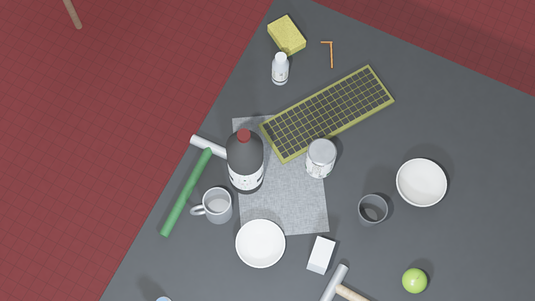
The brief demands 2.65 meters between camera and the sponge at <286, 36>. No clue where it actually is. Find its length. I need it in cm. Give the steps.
Distance ≈ 193.4 cm
Endpoints: (275, 20), (297, 51)
Size in the image = √((297 − 275)² + (51 − 20)²) = 38 px
Focal length ≈ 690 px
Actual size = distance × size in the image / focal length = 193.4 × 38 / 690 = 10.7 cm
